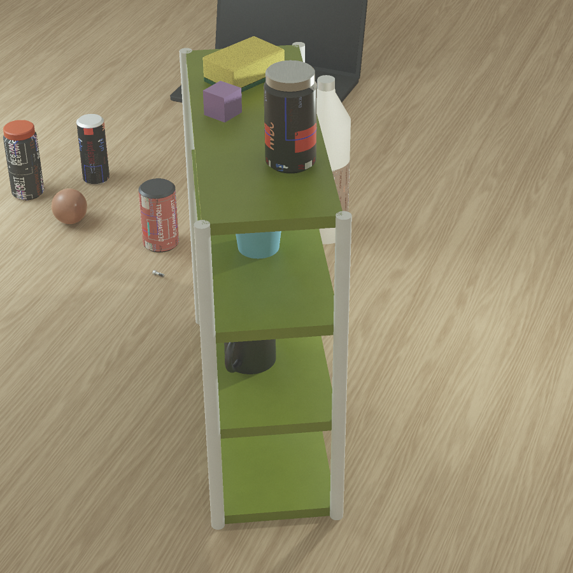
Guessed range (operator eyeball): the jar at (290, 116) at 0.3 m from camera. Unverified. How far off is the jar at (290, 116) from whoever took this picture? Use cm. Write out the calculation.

Physical span ≈ 13.5 cm
Opposite edges: (290, 60), (290, 173)
Span in the image = 173 - 60 = 113 px
Focal length ≈ 1260 px
Distance = focal length * physical span / span in the image = 1260 * 13.5 / 113 = 150.5 cm
